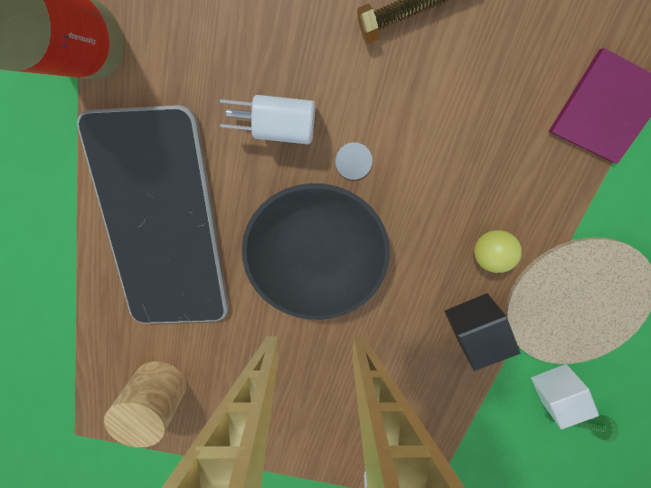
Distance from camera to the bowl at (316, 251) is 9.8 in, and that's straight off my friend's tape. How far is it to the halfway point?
4.9 in
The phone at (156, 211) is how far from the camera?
9.3 in
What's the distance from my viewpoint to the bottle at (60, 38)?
6.3 in
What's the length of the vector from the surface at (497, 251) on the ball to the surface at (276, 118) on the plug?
6.1 in
